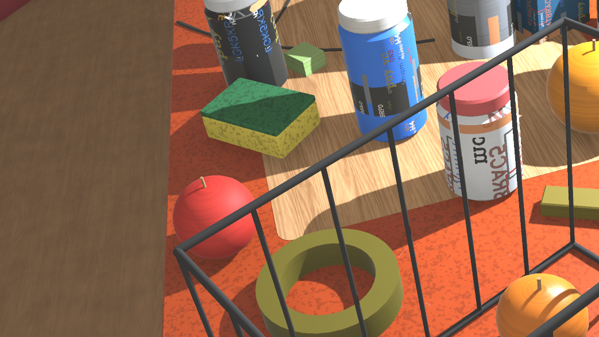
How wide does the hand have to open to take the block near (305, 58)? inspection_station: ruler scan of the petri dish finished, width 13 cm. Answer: Approximately 3.9 cm.
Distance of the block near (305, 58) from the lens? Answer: Approximately 96.2 cm.
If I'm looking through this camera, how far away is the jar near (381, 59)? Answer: Approximately 78.6 cm.
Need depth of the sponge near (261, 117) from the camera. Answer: Approximately 86.5 cm.
